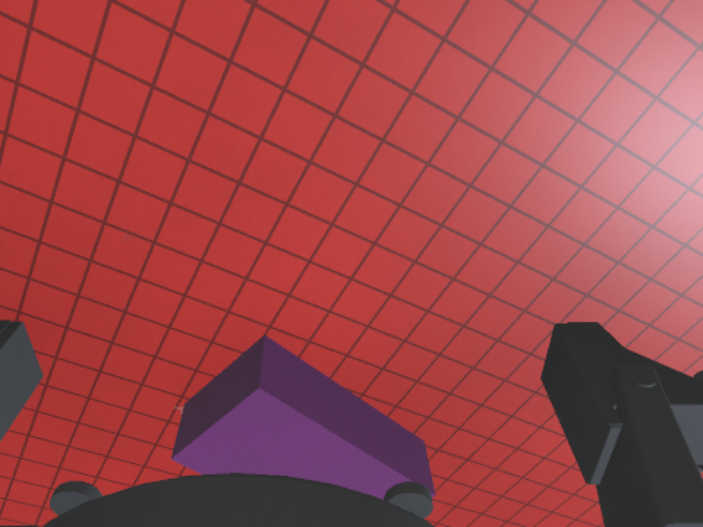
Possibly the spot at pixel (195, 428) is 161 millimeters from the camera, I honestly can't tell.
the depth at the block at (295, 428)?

110 millimeters.

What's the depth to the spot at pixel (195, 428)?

113 millimeters.

